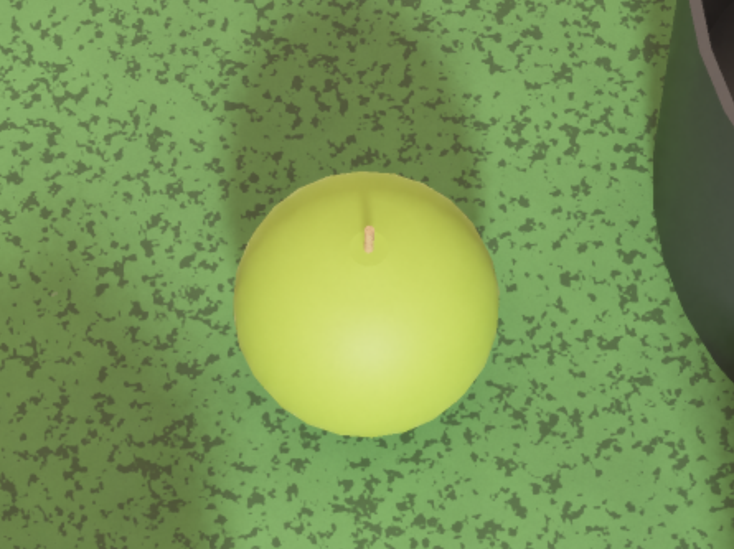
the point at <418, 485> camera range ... 863 millimeters.
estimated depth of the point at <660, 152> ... 877 millimeters.
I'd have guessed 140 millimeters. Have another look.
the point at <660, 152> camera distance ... 877 millimeters.
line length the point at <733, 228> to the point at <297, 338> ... 113 millimeters.
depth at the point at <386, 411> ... 830 millimeters.
